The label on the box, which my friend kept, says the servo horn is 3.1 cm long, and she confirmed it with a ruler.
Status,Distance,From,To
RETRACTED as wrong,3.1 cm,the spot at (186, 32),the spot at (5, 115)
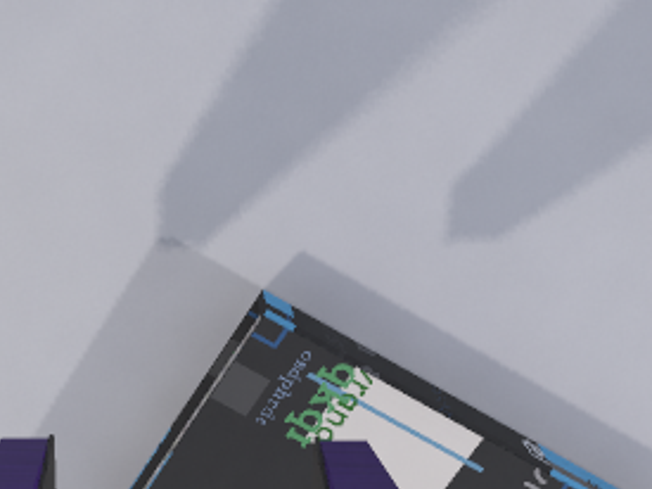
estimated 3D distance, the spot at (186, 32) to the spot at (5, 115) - 3.5 cm
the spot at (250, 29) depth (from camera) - 19.8 cm
